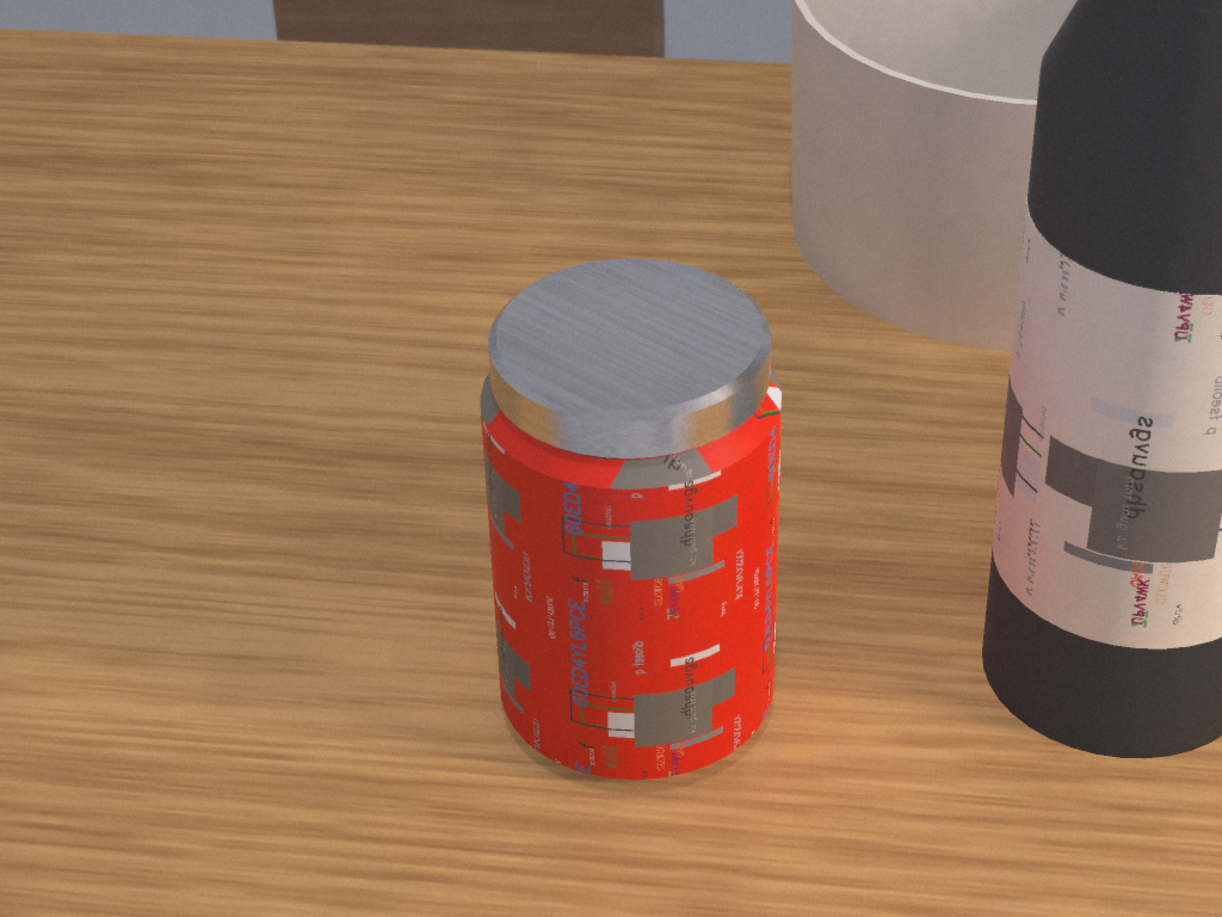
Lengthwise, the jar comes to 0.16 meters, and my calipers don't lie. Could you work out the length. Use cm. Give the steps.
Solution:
True span ≈ 16.0 cm (your figure)
No estimate is needed, so the answer is 16.0 cm.
